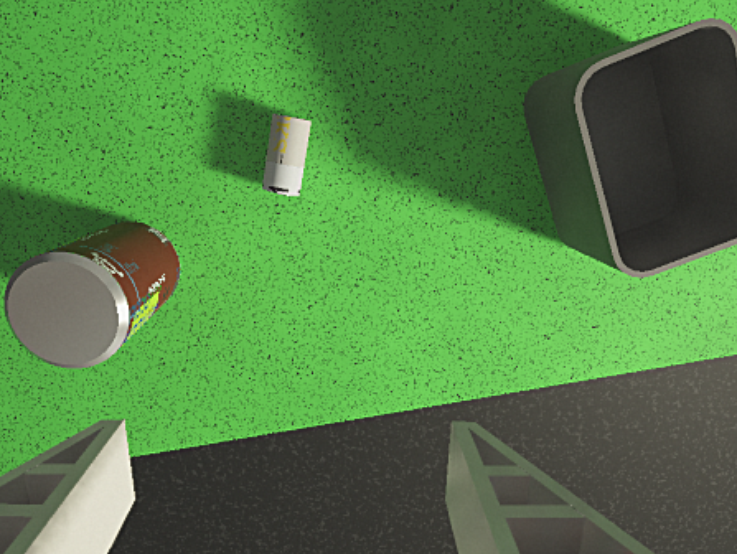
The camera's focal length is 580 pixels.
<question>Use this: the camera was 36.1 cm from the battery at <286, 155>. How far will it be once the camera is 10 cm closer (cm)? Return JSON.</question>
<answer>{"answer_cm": 26.1}</answer>
